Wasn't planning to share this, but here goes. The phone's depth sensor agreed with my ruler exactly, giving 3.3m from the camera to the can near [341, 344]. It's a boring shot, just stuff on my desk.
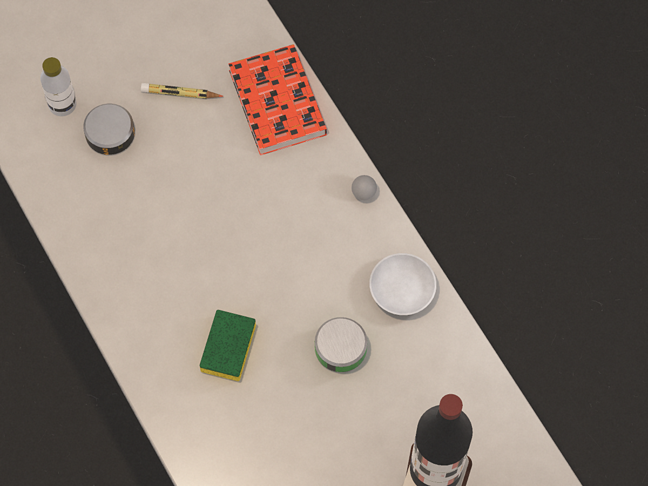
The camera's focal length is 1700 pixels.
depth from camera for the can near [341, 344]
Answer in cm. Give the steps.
Depth = 330.0 cm, as given
Answer: 330.0 cm
